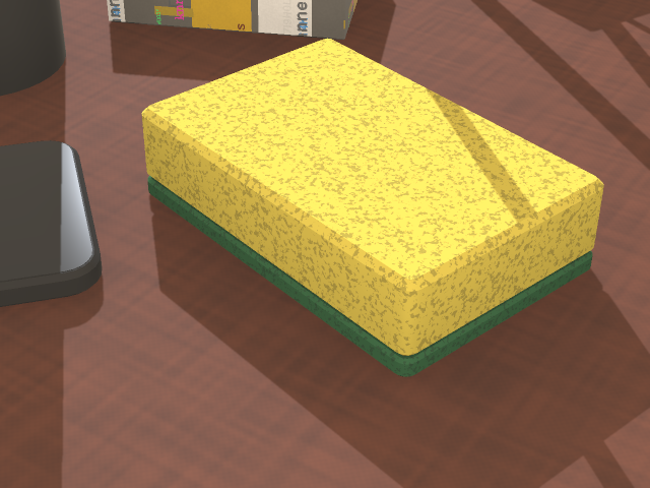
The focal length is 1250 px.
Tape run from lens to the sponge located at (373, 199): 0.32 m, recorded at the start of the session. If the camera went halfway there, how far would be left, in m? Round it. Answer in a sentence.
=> That comes to 0.16 m.
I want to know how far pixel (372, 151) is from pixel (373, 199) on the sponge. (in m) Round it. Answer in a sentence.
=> It comes to 0.02 m.
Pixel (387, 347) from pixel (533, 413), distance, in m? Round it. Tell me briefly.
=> Straight line: 0.04 m.
